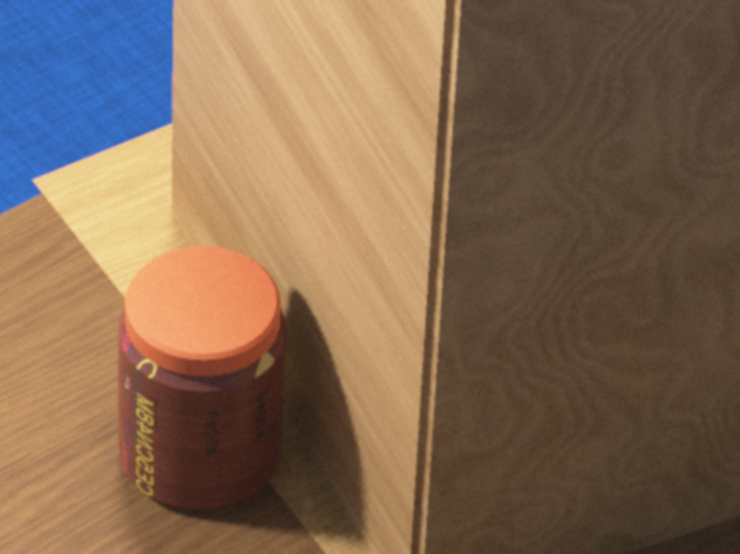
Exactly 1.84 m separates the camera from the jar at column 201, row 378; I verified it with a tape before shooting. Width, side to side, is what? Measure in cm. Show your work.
Depth = 184.0 cm (as stated)
Endpoints: (119, 377), (284, 377)
Apparent size = 284 - 119 = 165 px
Focal length: about 4890 px
Actual size = depth * apparent size / focal length = 184.0 * 165 / 4890 = 6.2 cm
